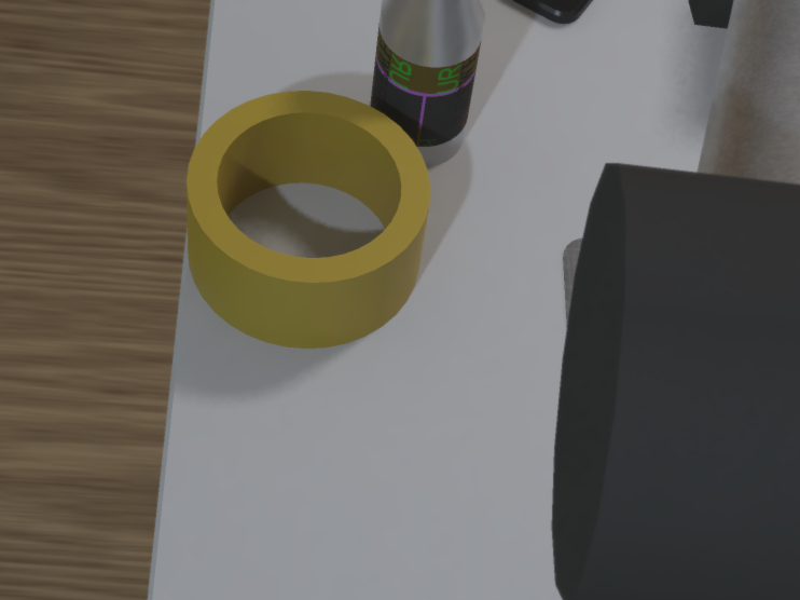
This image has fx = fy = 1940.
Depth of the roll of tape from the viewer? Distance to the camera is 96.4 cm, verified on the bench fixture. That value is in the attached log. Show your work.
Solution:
Depth ≈ 96.4 cm (given)
No estimate is needed, so the answer is 96.4 cm.
